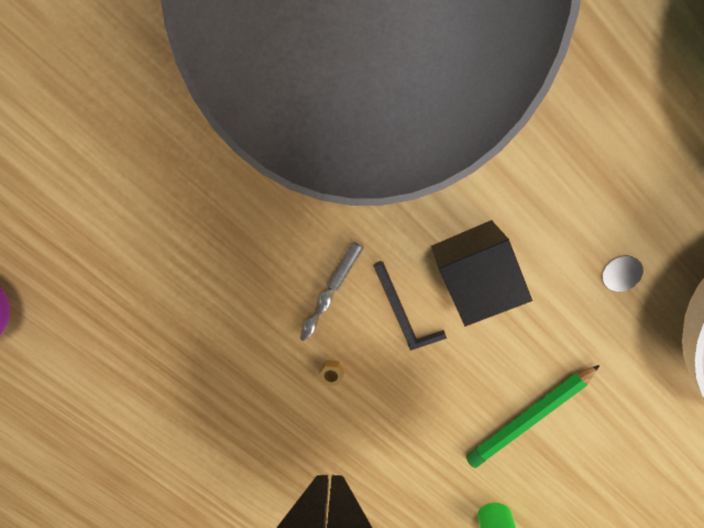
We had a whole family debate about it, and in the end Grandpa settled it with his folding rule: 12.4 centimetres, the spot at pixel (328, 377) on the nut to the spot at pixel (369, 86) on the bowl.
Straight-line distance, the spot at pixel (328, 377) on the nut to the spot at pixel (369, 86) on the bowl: 12.4 centimetres.
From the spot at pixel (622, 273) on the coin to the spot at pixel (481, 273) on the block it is 6.6 centimetres.
